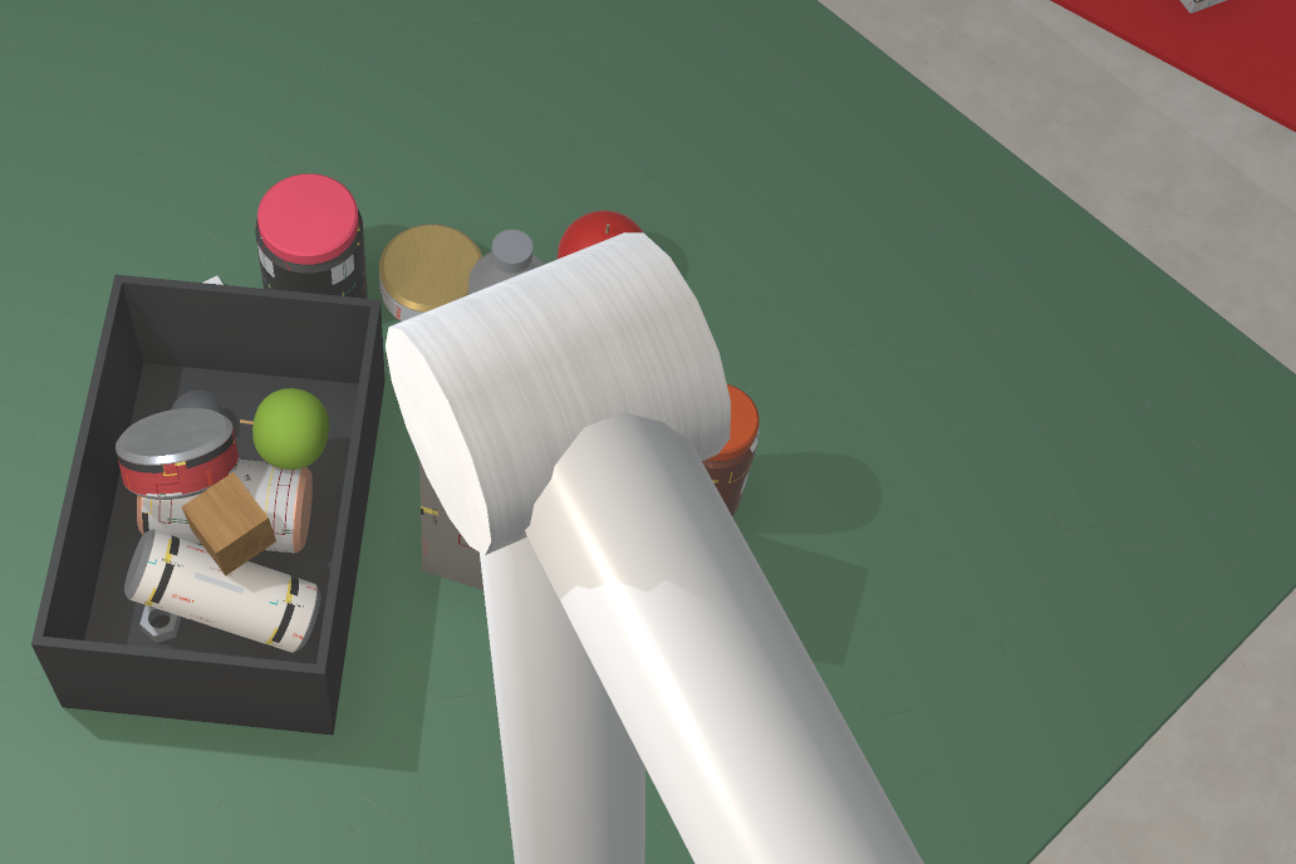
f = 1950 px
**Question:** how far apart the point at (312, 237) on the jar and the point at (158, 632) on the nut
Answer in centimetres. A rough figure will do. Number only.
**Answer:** 32

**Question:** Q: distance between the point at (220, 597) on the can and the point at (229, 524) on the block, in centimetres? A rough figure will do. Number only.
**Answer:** 6

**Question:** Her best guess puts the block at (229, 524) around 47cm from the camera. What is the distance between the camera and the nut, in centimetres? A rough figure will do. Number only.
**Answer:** 143

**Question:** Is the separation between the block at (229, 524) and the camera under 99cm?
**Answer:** nope

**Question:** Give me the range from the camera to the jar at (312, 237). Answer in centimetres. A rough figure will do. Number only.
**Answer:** 147

